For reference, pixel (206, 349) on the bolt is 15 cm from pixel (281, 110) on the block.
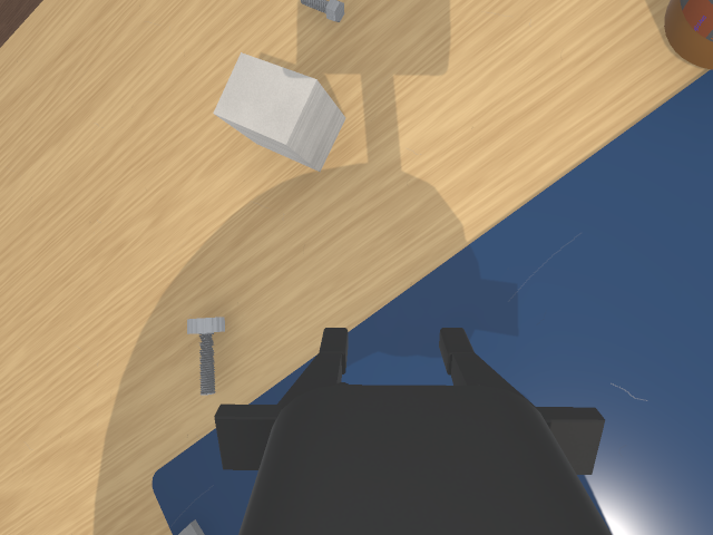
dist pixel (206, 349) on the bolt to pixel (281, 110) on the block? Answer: 15 cm
